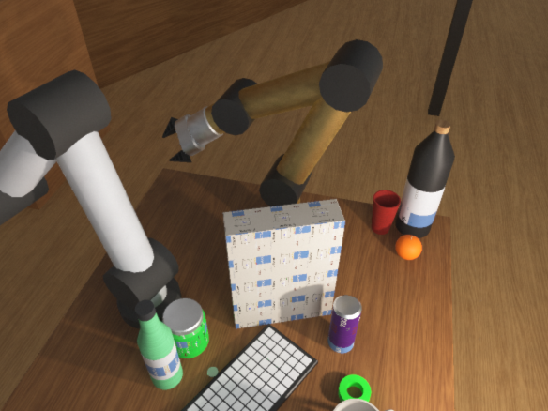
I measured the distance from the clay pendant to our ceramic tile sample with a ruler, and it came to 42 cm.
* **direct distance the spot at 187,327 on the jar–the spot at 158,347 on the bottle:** 9 cm
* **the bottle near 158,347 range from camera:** 78.8 cm
